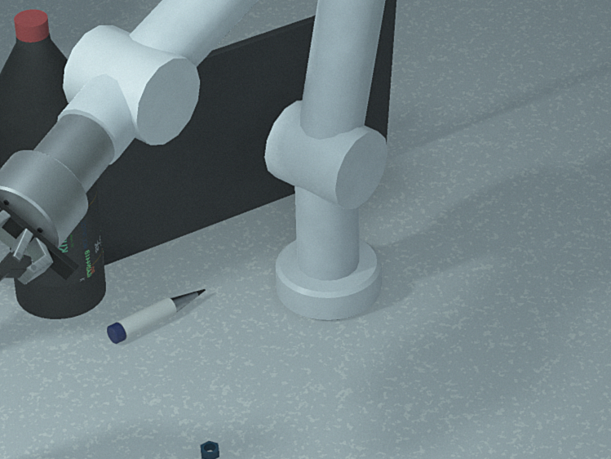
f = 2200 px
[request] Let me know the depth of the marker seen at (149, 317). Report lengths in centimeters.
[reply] 209
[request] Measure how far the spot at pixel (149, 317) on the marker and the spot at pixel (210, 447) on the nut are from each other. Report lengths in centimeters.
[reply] 18
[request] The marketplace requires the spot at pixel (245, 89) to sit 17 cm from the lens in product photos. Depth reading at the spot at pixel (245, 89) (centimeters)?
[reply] 214
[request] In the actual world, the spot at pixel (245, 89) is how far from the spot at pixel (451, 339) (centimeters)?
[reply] 32
